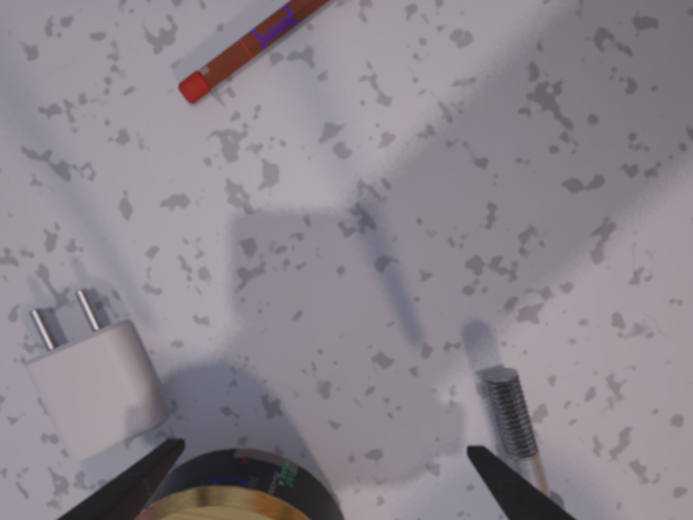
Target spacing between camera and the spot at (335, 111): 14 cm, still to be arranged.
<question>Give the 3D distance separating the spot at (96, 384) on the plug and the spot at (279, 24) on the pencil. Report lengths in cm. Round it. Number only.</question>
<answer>14</answer>
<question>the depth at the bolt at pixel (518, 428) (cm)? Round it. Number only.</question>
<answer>16</answer>
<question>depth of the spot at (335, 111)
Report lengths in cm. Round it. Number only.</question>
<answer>16</answer>
